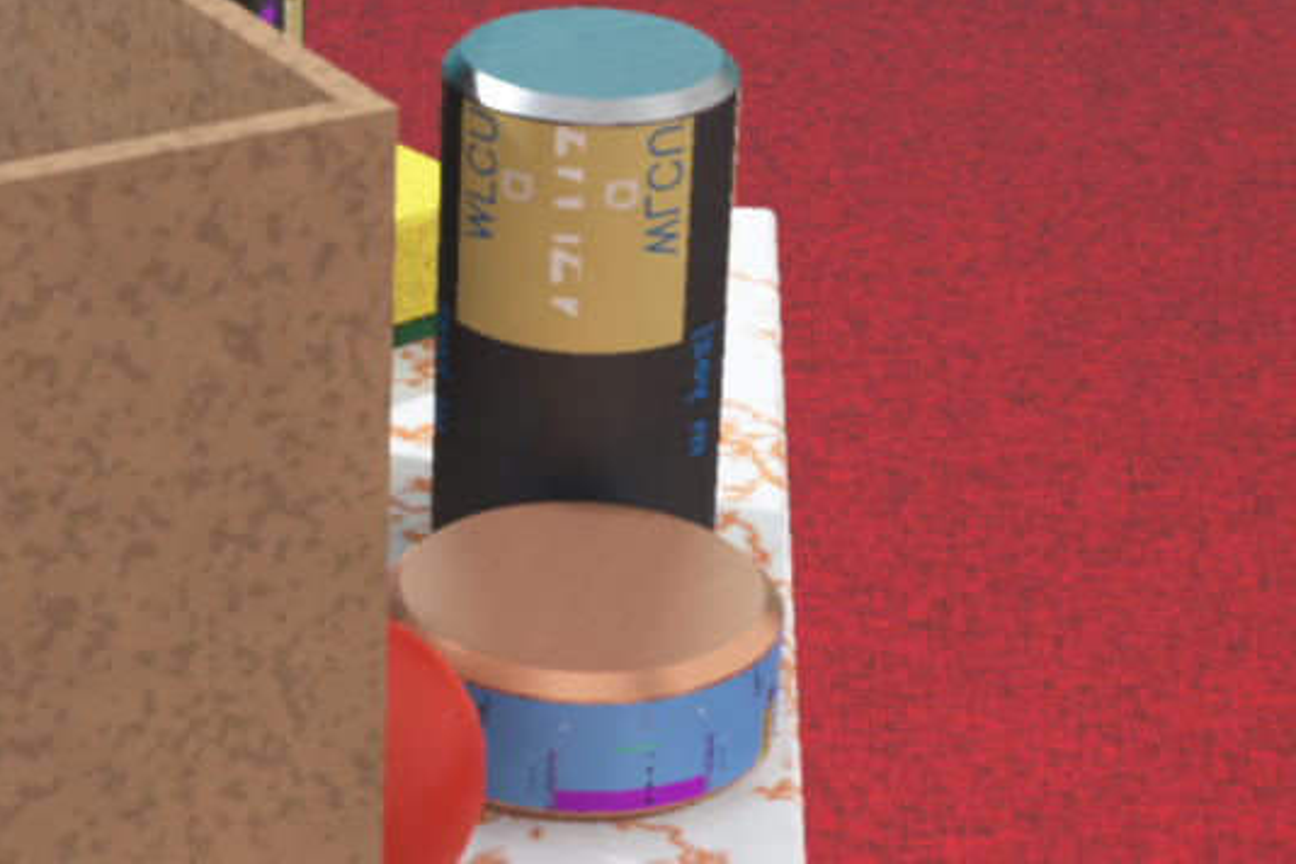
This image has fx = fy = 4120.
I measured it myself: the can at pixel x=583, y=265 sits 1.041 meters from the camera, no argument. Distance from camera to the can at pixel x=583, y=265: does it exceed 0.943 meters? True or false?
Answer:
True.
